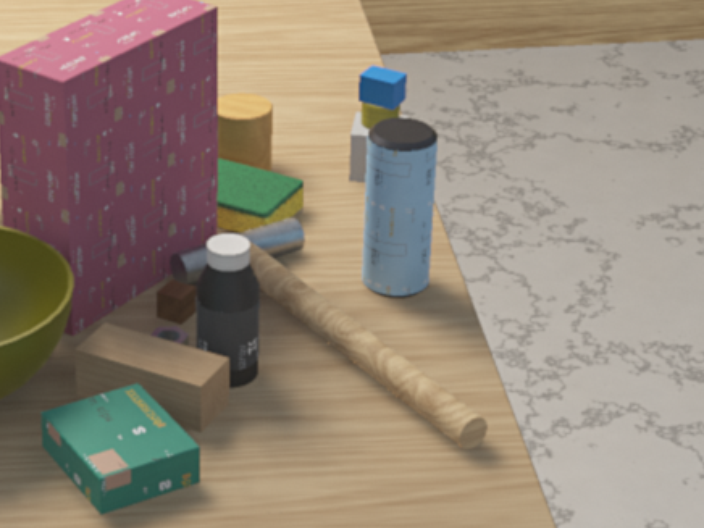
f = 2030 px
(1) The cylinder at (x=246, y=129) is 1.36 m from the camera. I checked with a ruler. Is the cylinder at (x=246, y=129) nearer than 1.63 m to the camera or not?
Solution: yes
